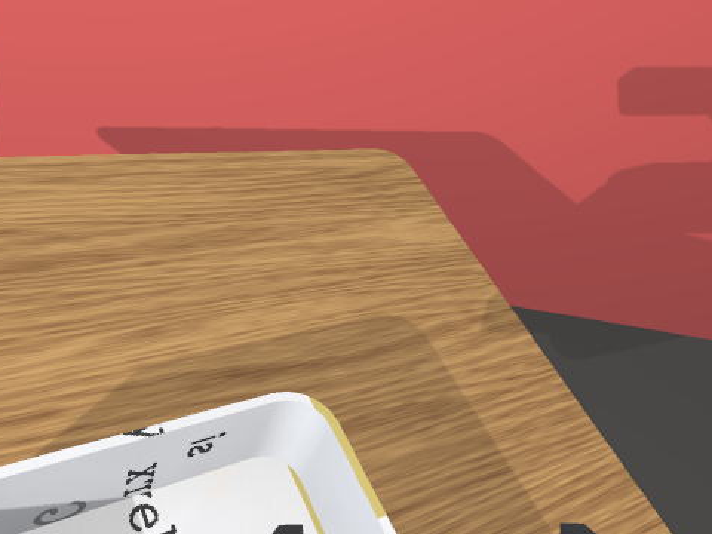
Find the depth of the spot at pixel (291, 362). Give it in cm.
around 23.7 cm
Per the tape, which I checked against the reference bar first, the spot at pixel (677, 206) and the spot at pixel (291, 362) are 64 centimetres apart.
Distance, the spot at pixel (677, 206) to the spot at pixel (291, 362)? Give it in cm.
64 cm
